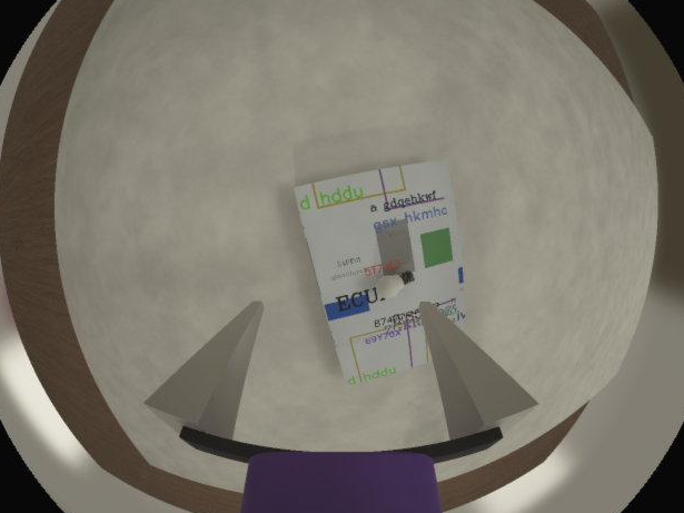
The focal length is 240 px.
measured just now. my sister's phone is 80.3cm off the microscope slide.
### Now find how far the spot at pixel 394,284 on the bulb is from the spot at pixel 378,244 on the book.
3.8cm.

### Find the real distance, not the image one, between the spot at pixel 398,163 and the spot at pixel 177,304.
28.4cm.

